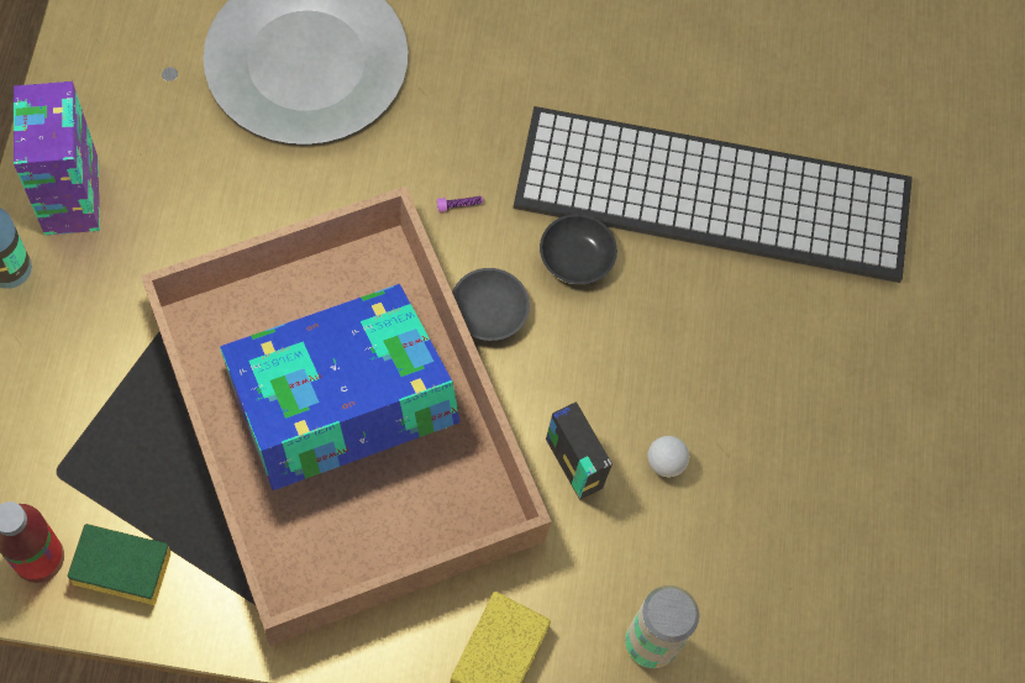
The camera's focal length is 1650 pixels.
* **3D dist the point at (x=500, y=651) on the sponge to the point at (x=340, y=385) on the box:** 0.3 m
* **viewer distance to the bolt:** 1.9 m
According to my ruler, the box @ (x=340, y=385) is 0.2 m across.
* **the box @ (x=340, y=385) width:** 0.2 m
